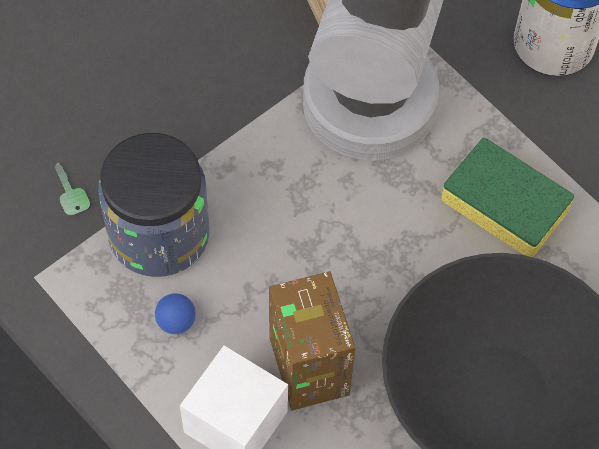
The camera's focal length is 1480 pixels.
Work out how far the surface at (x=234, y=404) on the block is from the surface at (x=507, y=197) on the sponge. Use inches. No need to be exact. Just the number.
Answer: 12
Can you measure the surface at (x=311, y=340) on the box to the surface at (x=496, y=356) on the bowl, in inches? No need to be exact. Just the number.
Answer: 7
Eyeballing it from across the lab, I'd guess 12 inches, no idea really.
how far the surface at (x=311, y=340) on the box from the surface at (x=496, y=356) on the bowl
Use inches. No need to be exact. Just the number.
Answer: 7
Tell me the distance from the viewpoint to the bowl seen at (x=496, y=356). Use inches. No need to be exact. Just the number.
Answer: 47
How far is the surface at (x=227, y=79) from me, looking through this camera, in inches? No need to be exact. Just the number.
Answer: 52
